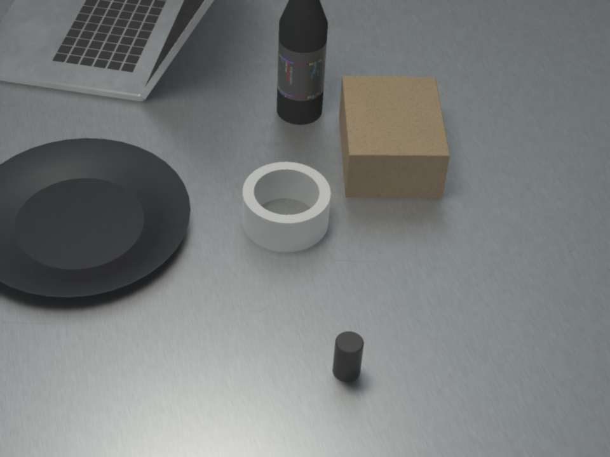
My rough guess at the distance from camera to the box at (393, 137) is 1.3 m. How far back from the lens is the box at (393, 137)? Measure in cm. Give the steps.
Actual size ≈ 13.0 cm
Endpoints: (340, 137), (446, 137)
Size in pixels = 446 − 340 = 106 px
Focal length ≈ 1110 px
Distance from the camera = focal length × actual size ÷ size in pixels = 1110 × 13.0 ÷ 106 = 136.1 cm
